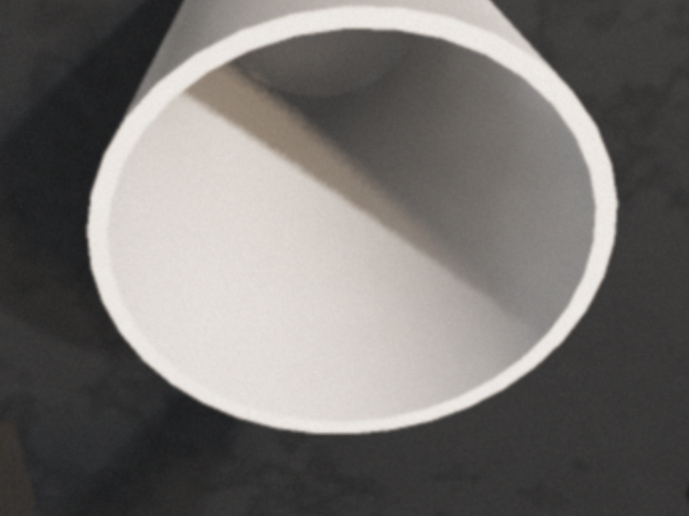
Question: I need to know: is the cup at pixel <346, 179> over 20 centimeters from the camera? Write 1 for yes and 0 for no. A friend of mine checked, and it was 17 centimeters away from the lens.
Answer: 0

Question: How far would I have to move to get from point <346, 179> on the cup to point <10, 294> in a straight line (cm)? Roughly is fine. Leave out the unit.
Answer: 9

